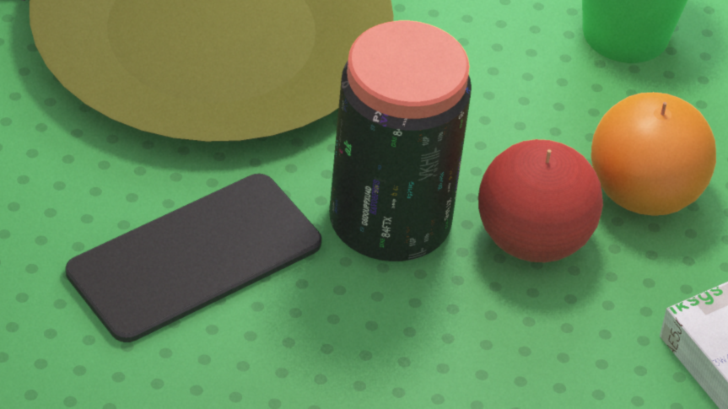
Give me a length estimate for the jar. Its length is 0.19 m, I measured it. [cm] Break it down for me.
Physical span = 19.0 cm (from the question)
There's nothing to calculate: the length is 19.0 cm.
